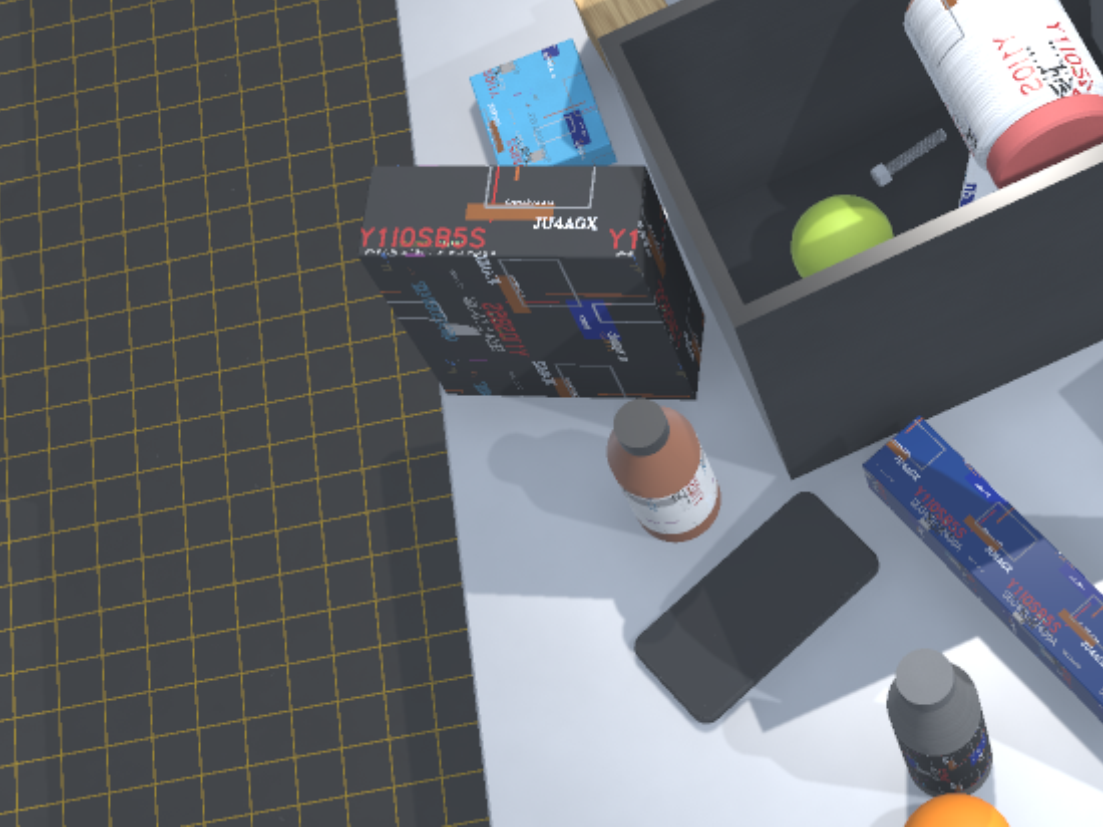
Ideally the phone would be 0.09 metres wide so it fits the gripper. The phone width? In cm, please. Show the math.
Distance from the camera ~ 150.3 cm
Edge pixels: (719, 565), (793, 646)
Span in the image = sqrt((793 - 719)**2 + (646 - 565)**2) = 110 px
Focal length ~ 2570 px
True span = distance from the camera * span in the image / focal length = 150.3 * 110 / 2570 = 6.4 cm
